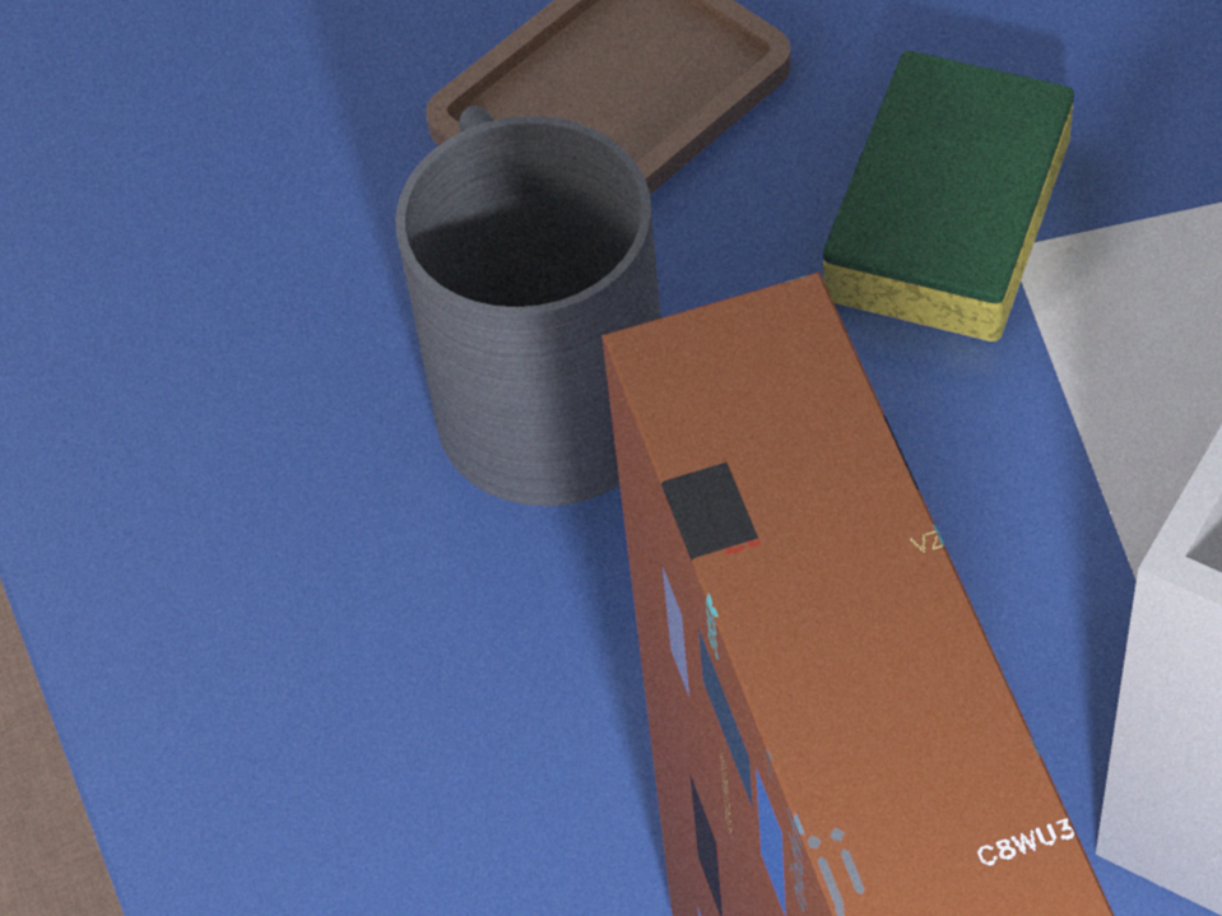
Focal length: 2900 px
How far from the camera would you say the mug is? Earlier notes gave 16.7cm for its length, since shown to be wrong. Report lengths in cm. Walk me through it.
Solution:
Real size ≈ 13.4 cm
Edge pixels: (514, 117), (549, 504)
Size in the image = √((549 - 514)² + (504 - 117)²) = 389 px
Distance from the camera = focal length × real size / size in the image = 2900 × 13.4 / 389 = 99.9 cm
